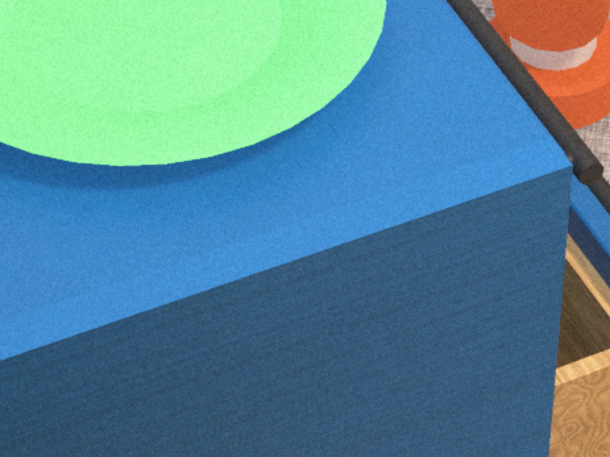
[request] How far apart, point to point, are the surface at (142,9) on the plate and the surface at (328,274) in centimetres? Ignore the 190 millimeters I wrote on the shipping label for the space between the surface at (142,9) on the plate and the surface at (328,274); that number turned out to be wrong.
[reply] 14
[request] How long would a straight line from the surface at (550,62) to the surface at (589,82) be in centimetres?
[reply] 2.5
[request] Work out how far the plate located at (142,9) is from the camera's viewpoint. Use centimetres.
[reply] 88.7
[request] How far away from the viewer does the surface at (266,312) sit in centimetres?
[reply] 81.2
